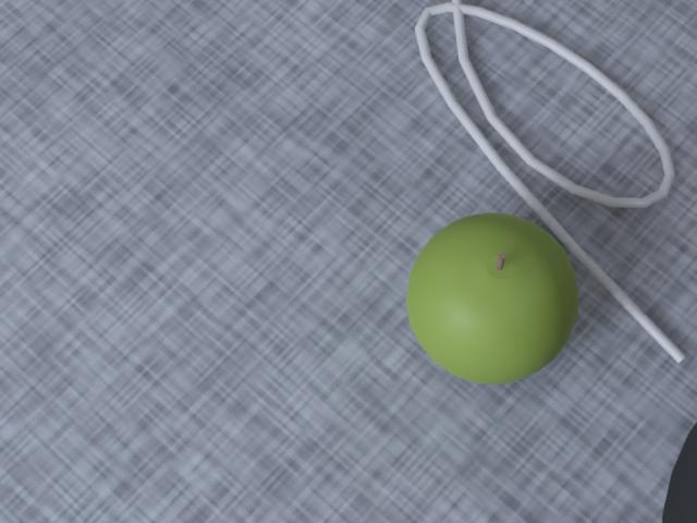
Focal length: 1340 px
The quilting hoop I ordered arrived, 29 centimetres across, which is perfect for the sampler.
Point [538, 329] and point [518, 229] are 3.9 centimetres apart.
